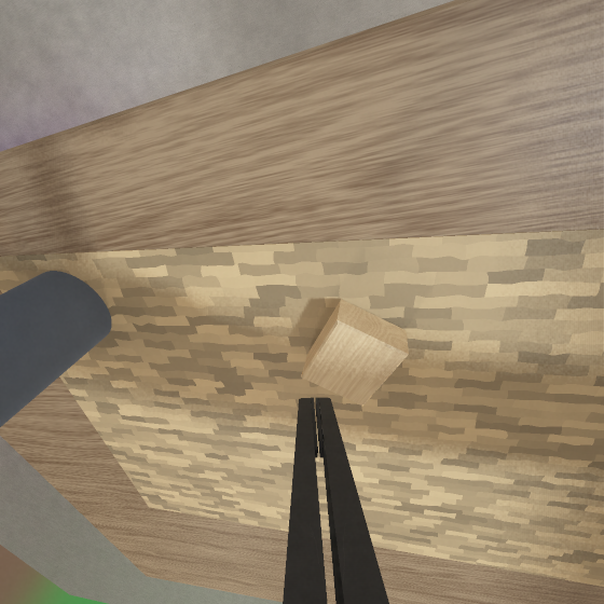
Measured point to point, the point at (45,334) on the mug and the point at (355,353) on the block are 19 centimetres apart.
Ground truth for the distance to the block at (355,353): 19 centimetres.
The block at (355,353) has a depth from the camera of 19 centimetres.
